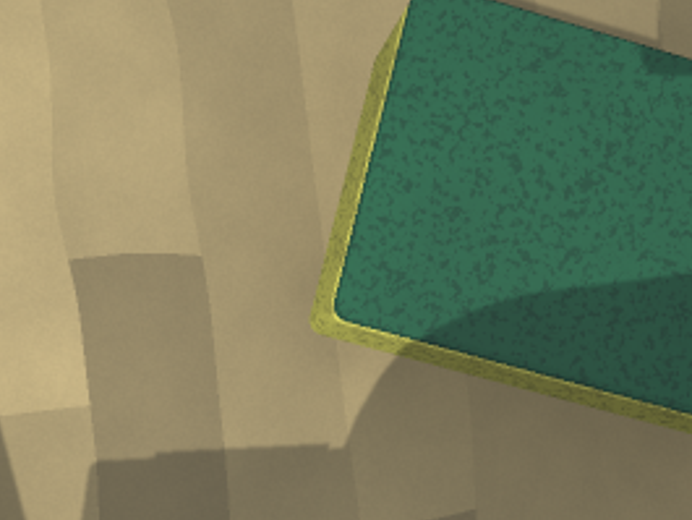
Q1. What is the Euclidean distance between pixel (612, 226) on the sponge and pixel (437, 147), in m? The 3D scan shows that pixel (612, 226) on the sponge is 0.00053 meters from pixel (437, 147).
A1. I think there's been a mix-up: it looks like 0.04 meters, not 0.00053 meters.

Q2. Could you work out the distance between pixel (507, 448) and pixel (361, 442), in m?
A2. Just about 0.03 meters.

